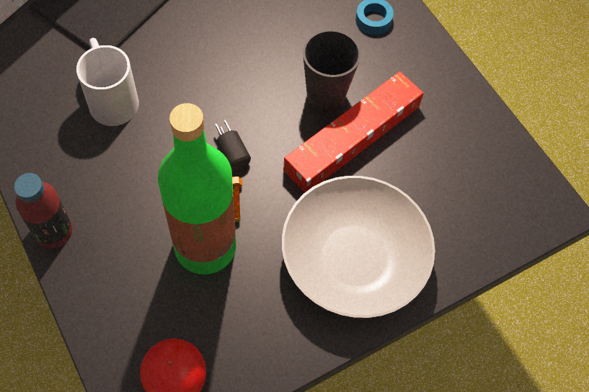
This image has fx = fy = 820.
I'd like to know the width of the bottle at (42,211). 45 millimeters
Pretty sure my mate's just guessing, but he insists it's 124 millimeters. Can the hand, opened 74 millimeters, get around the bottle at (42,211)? Yes
